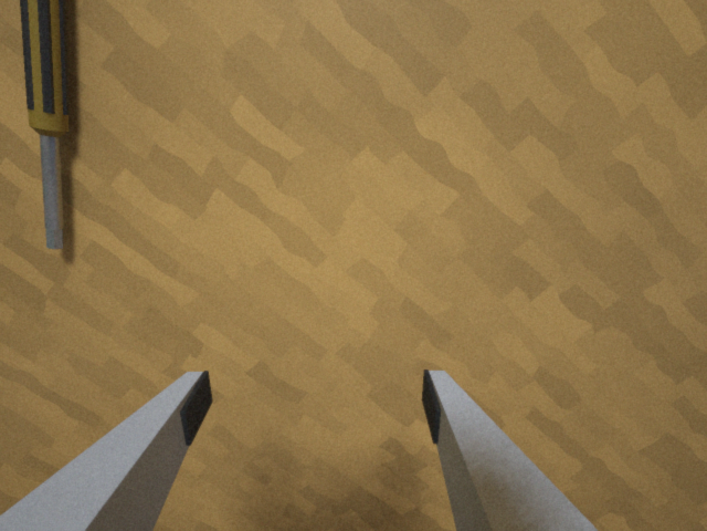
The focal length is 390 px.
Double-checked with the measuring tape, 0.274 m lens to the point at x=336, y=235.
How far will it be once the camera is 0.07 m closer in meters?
It works out to 0.204 m.

